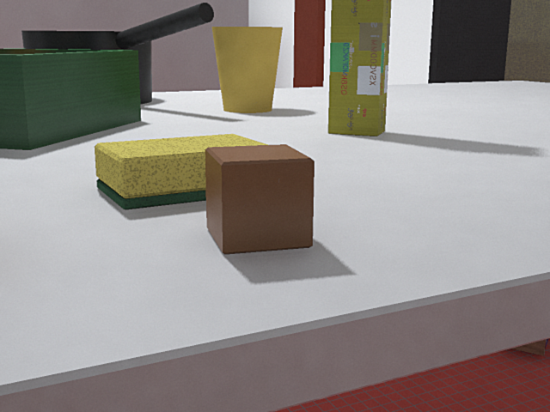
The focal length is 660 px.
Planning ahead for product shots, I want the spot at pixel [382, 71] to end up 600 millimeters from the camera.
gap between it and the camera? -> around 610 millimeters
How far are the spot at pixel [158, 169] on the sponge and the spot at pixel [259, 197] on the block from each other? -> around 97 millimeters
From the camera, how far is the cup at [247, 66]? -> around 774 millimeters
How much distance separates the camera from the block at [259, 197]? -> around 280 millimeters
